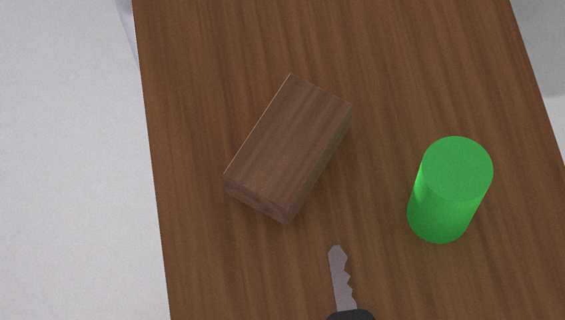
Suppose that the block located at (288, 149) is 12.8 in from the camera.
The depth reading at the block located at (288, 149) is 12.8 in.
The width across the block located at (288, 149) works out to 1.3 in.
